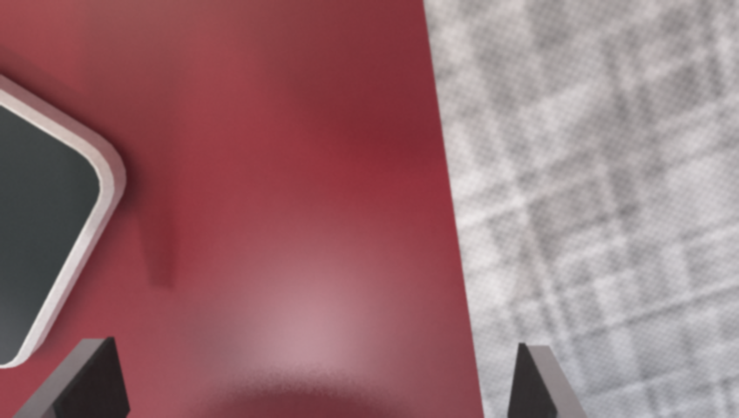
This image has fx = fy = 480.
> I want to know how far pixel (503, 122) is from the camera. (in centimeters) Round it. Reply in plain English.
Around 10 centimetres.
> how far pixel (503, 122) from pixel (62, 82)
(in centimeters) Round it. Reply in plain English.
Looks like 9 centimetres.
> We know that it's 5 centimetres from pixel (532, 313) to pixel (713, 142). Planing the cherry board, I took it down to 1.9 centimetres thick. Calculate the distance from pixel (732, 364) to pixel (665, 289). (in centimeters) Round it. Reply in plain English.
Straight line: 3 centimetres.
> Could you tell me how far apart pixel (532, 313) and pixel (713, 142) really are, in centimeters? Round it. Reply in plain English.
Using the given value, 5 centimetres.
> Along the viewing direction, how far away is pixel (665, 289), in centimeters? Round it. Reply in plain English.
That's 11 centimetres.
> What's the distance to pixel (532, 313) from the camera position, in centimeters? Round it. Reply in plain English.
11 centimetres.
